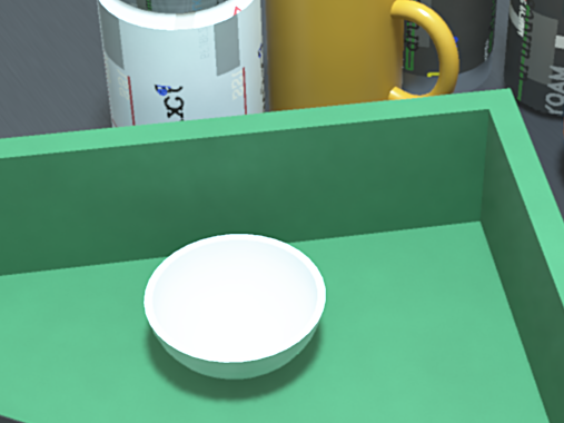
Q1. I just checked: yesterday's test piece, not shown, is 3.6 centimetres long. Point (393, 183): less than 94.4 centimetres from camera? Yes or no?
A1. yes

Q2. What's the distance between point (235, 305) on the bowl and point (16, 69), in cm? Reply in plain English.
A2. 23.1 centimetres or so.

